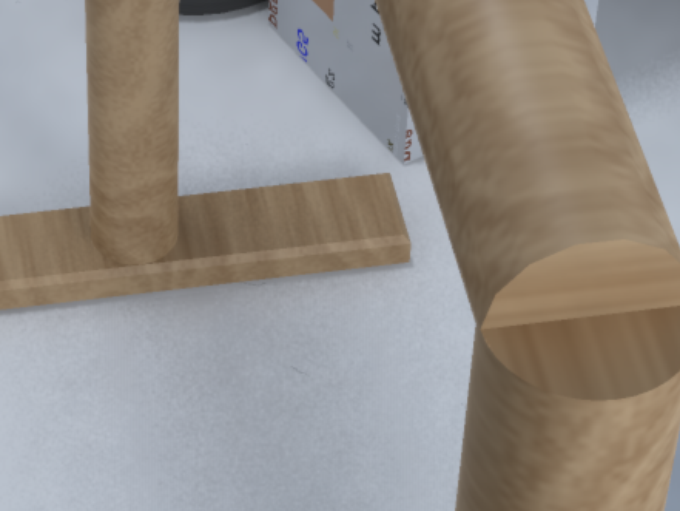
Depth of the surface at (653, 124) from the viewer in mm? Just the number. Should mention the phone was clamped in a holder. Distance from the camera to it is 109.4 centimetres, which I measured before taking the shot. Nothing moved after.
1094

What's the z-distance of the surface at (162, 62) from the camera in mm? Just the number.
950

